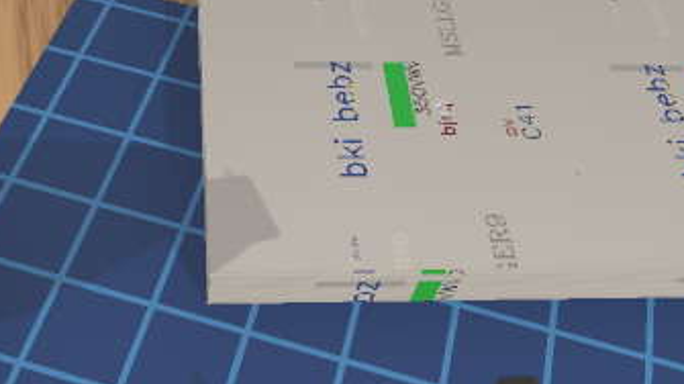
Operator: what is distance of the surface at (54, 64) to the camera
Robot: 11.3 in.
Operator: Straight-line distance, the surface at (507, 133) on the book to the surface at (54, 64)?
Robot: 6 in.
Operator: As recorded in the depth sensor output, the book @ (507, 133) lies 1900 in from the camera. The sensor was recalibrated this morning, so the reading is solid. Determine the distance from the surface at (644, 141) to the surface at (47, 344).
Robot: 7.6 in.
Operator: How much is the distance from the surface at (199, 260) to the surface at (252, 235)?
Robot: 0.9 in.
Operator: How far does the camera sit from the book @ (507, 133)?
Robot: About 10.9 in, going by the photo. Is 1900 in a typo?
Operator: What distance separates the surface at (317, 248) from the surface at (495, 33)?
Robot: 4.4 in.
